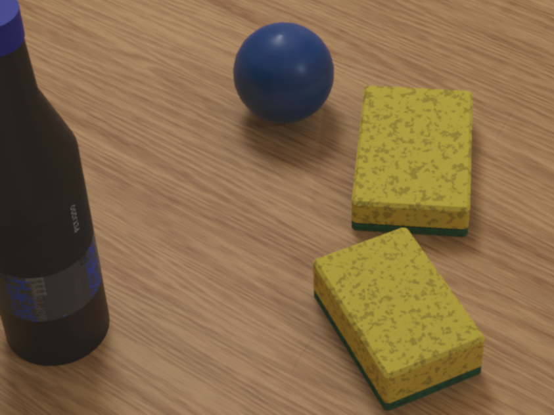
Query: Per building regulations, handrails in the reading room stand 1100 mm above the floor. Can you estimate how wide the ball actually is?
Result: The ball measures 65 mm across.
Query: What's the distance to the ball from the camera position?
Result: The ball is at a depth of 882 mm.
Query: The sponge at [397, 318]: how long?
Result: The longest visible dimension of the sponge at [397, 318] is 98 mm.
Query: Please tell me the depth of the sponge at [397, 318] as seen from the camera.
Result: The z-distance from the camera to the sponge at [397, 318] is 767 mm.
